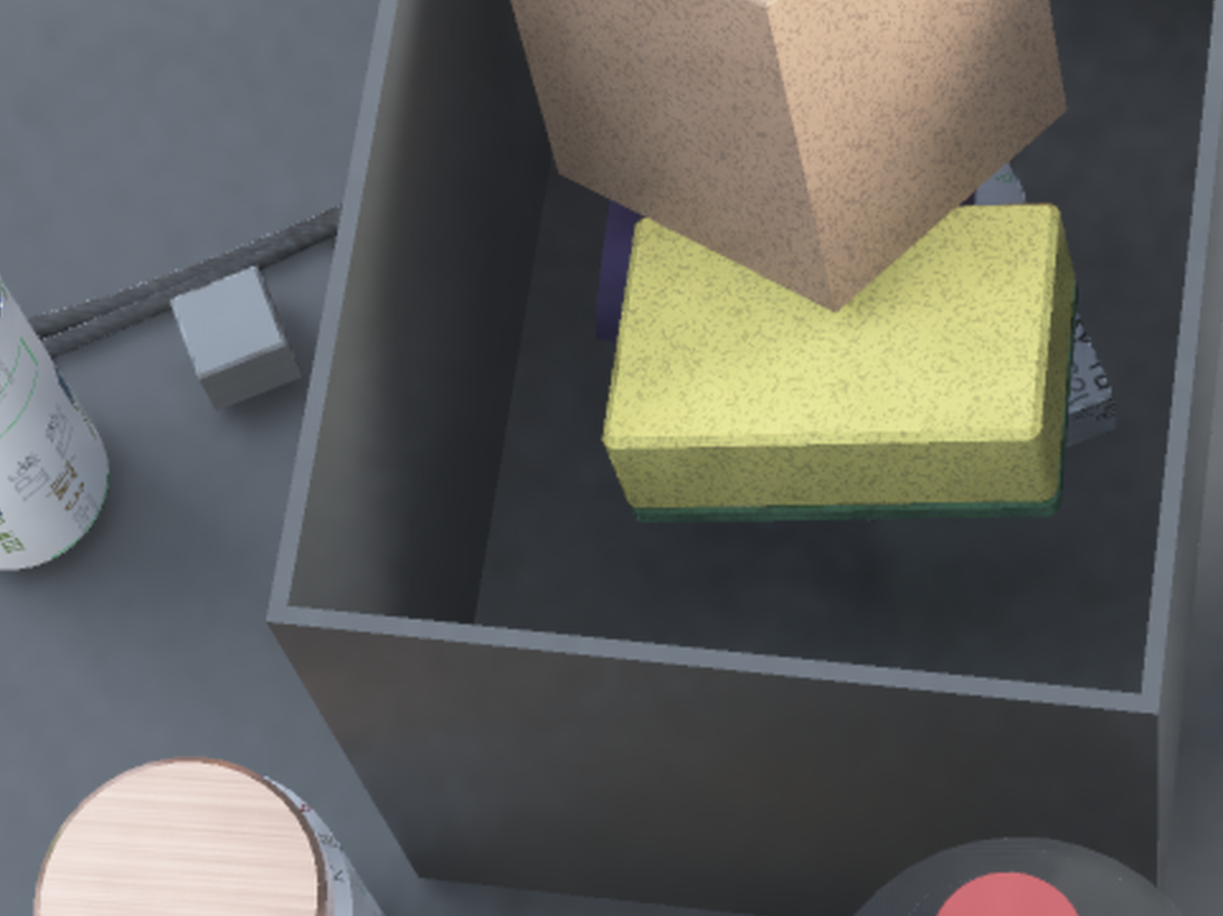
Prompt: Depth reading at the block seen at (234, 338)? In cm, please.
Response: 121 cm.

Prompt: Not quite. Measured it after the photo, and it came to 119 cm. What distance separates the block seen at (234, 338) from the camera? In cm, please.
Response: 119 cm.

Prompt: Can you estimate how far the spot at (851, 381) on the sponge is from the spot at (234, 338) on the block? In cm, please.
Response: 23 cm.

